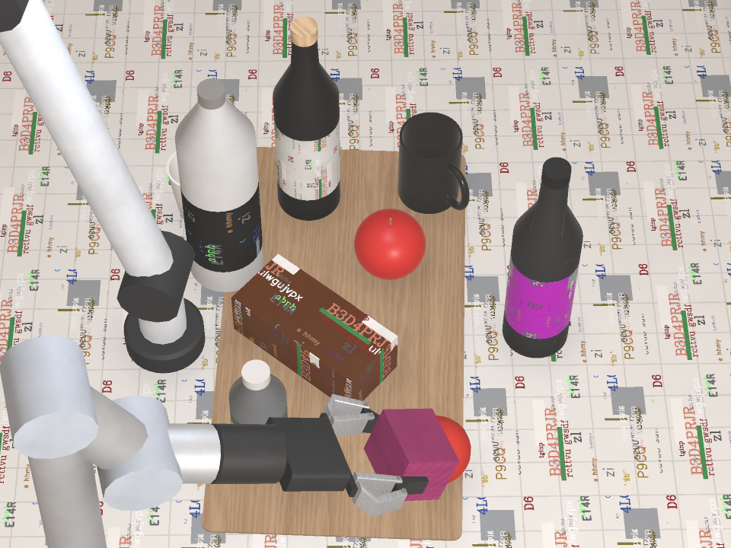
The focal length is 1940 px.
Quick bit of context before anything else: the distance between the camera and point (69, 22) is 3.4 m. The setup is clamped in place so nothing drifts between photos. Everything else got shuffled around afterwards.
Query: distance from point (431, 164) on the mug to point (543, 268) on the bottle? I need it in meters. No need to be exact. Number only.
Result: 0.3
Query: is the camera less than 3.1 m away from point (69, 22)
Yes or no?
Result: No
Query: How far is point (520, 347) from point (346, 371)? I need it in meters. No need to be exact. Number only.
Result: 0.3
